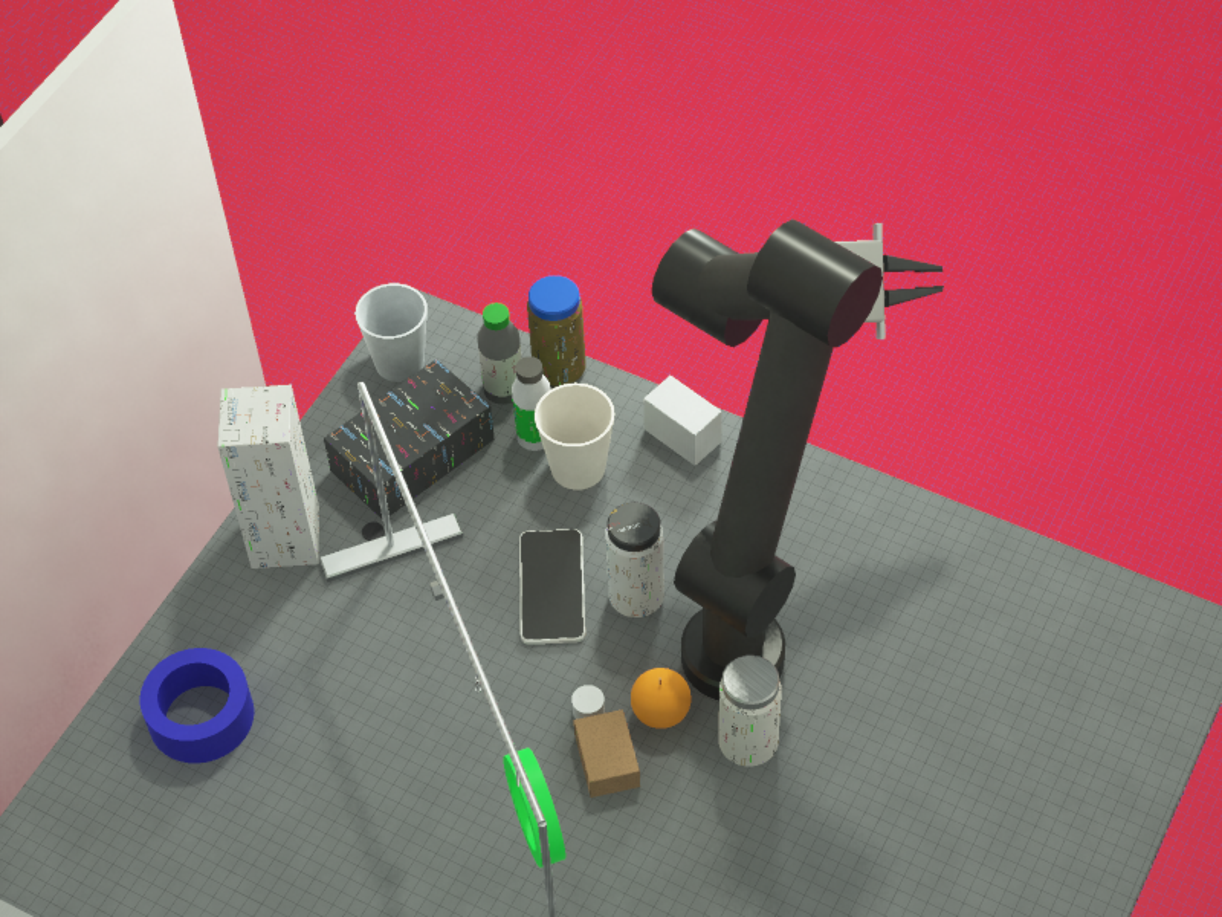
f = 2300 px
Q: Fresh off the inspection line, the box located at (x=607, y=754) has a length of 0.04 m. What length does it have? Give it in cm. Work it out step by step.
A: Real size = 4.0 cm (your figure)
There's nothing to calculate: the length is 4.0 cm.
